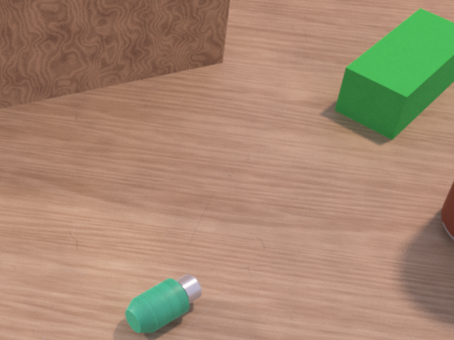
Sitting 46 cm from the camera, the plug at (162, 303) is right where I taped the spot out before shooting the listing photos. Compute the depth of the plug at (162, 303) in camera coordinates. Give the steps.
Depth = 46.0 cm (as stated)
Answer: 46.0 cm
